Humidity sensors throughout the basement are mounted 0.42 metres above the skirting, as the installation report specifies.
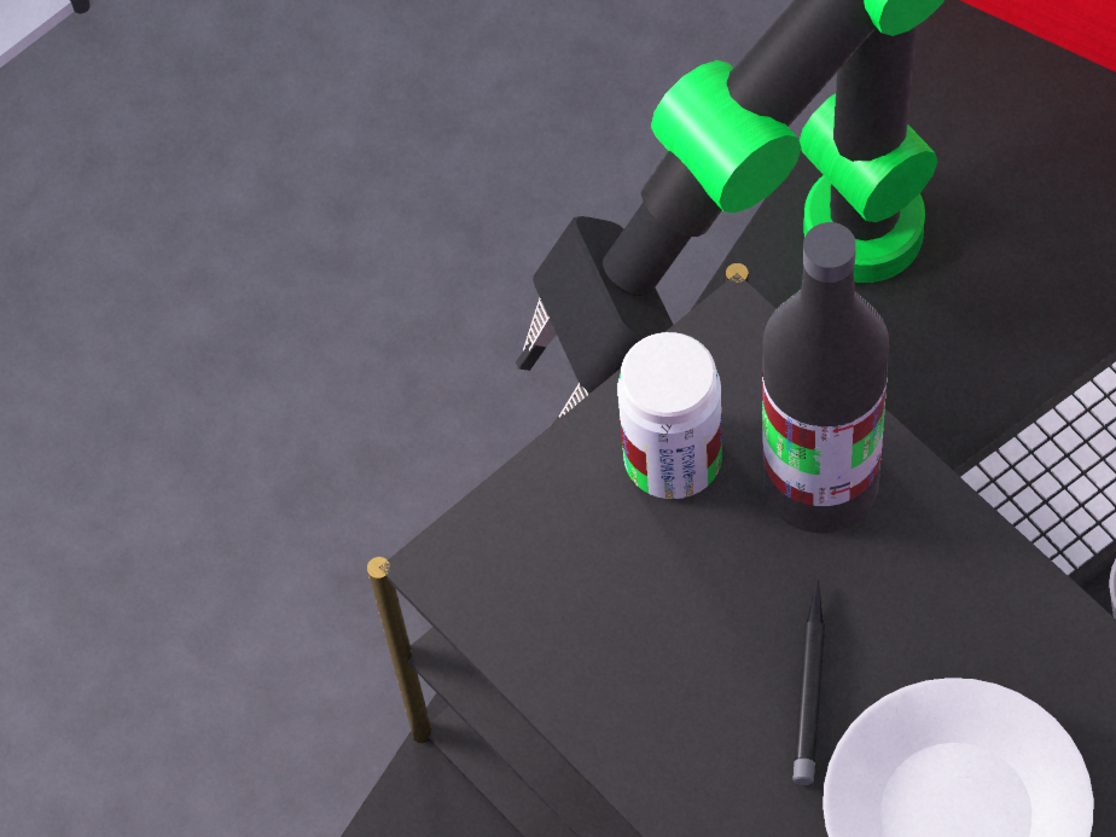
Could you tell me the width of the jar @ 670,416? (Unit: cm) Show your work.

Distance from the camera ≈ 197.5 cm
Edge pixels: (619, 417), (720, 413)
Span in pixels = √((720 − 619)² + (417 − 413)²) = 101 px
Focal length ≈ 3150 px
Physical span = distance from the camera × span in pixels ÷ focal length = 197.5 × 101 ÷ 3150 = 6.3 cm
